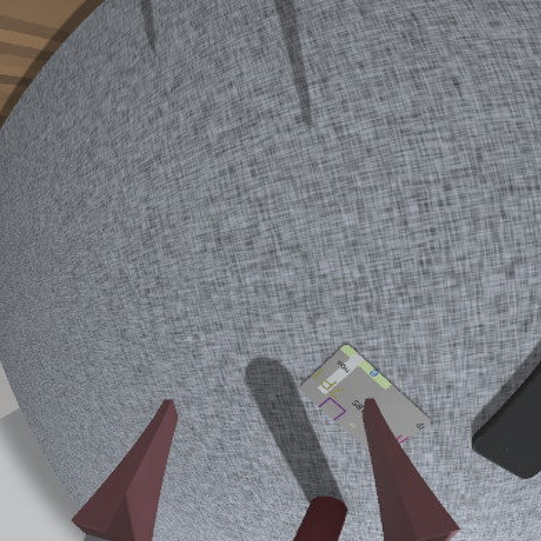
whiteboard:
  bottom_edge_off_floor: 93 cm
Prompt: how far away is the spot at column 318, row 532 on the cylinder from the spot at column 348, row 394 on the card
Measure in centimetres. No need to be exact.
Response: 13

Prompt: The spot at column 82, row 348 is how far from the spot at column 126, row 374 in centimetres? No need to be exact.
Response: 9

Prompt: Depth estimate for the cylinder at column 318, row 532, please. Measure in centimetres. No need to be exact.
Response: 19

